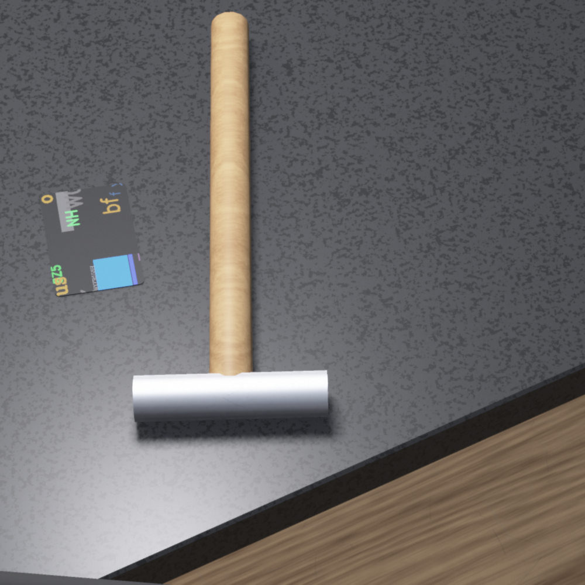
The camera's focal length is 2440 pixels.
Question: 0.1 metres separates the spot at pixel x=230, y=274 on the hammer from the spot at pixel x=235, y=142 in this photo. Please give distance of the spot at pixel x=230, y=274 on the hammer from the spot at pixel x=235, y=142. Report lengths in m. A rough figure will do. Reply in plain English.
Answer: It comes to 0.1 metres.

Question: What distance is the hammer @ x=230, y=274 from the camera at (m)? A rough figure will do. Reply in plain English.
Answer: 1.3 metres from the camera.

